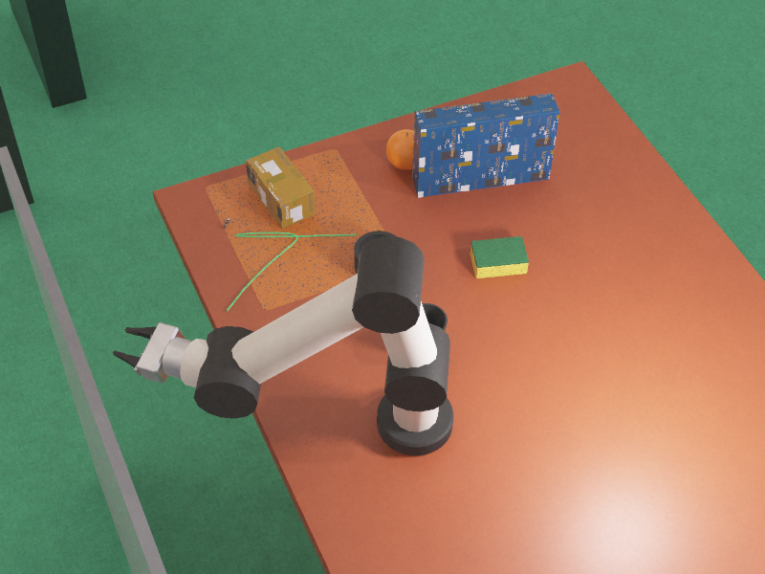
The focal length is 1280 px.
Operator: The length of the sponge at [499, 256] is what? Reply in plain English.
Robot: Roughly 0.1 meters.
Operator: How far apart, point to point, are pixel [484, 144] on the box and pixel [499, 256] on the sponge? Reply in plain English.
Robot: approx 0.23 meters
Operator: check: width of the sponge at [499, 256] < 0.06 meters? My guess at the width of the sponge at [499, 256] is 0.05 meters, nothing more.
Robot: No.
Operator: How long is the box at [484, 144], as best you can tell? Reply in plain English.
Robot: 0.28 meters or so.
